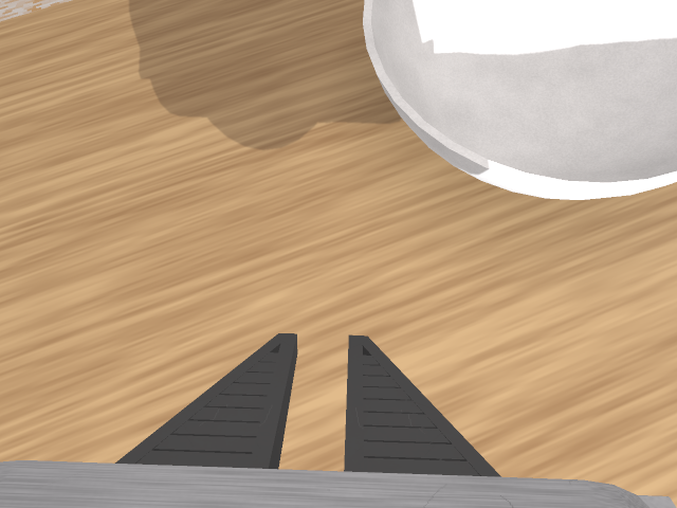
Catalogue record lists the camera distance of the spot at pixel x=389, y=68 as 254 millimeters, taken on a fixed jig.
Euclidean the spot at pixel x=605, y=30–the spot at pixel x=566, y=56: 24 millimeters
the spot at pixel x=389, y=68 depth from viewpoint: 254 millimeters
